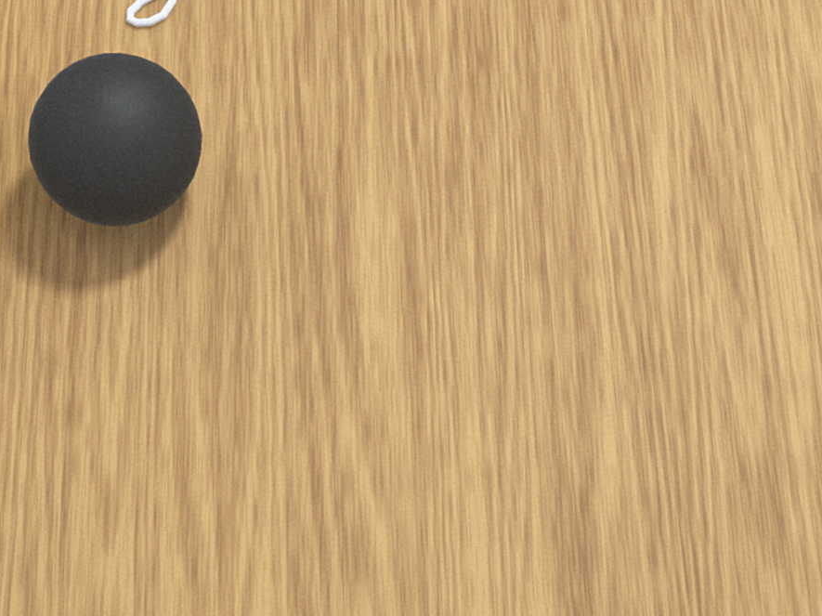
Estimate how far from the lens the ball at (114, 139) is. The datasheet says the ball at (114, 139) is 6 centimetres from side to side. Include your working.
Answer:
Real size ≈ 6.0 cm (given)
Edge pixels: (28, 139), (202, 139)
Size in the image = 202 - 28 = 174 px
Focal length ≈ 1860 px
Distance from the camera = focal length · real size / size in the image = 1860 · 6.0 / 174 = 64.1 cm
